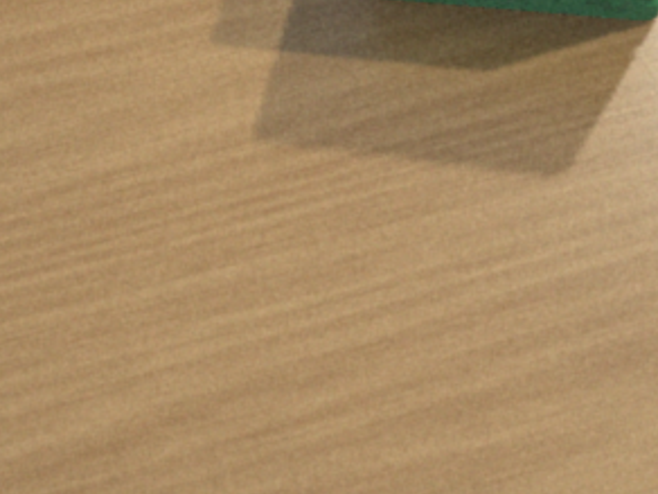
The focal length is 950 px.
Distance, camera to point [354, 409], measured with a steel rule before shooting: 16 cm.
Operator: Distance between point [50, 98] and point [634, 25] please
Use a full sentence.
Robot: From point [50, 98] to point [634, 25] it is 12.5 cm.
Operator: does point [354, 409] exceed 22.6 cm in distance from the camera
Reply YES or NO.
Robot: NO
